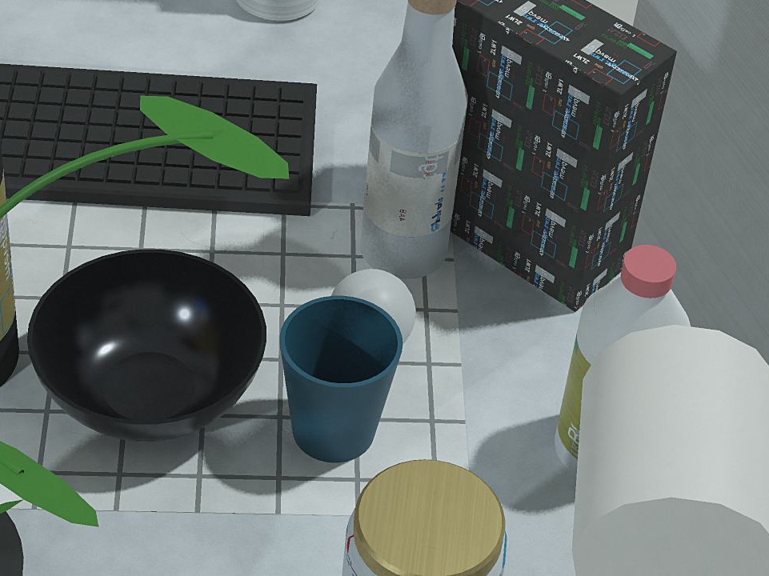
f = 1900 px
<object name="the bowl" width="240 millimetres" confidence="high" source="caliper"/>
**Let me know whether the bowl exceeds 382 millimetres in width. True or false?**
false

